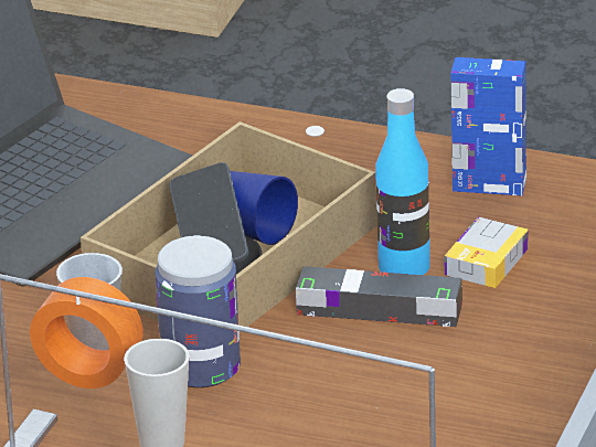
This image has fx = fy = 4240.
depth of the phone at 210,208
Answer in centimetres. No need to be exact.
488cm

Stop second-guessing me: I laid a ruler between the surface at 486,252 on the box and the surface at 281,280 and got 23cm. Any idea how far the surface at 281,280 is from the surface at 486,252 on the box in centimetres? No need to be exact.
23cm

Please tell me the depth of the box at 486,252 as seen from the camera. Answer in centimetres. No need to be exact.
470cm

